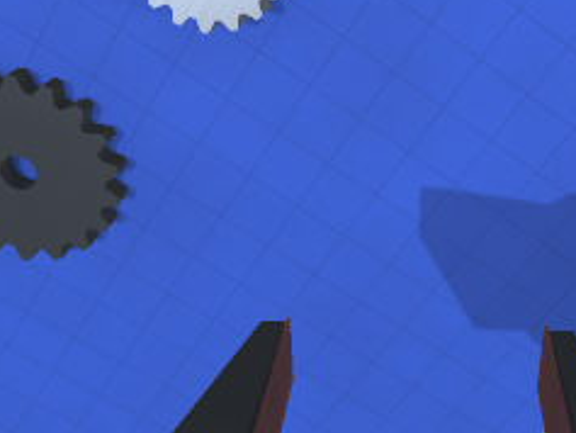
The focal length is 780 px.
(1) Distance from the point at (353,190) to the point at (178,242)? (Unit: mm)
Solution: 54
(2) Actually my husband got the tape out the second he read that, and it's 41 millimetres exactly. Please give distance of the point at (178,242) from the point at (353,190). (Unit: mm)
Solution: 41
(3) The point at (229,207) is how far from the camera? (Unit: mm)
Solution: 172
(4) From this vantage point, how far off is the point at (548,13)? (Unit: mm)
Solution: 141
